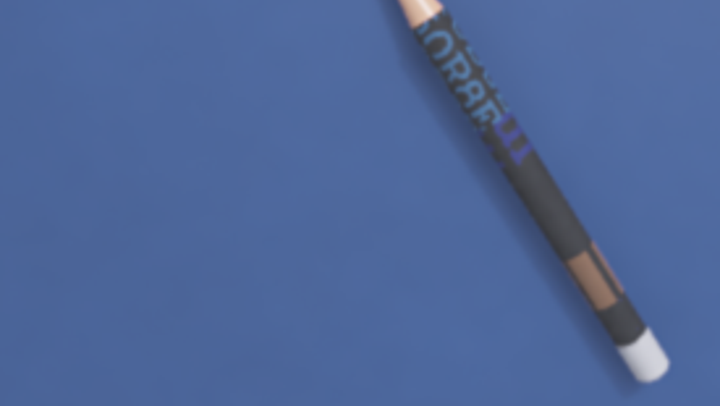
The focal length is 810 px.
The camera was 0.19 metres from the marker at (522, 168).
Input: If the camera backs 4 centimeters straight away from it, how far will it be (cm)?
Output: 23 centimeters
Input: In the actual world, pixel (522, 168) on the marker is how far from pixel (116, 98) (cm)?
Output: Approximately 9.9 centimeters
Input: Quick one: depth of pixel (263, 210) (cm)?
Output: Approximately 21.4 centimeters
